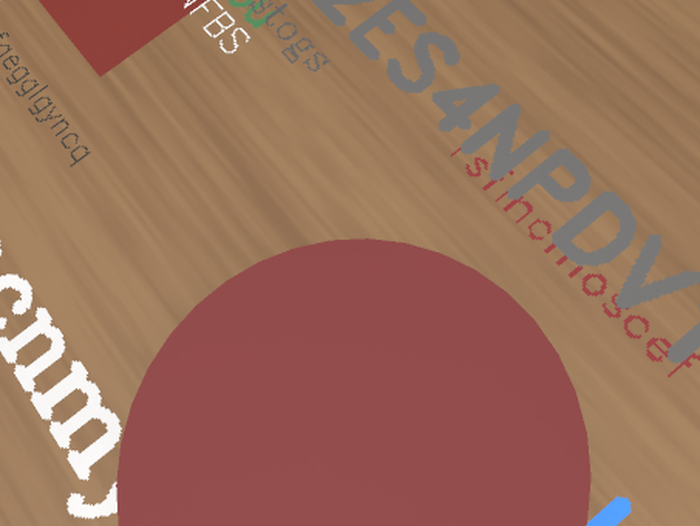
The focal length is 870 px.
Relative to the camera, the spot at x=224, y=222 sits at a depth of 21.6 cm.
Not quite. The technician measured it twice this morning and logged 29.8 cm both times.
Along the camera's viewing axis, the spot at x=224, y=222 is 29.8 cm out.
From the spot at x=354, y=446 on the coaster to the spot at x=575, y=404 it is 6.6 cm.
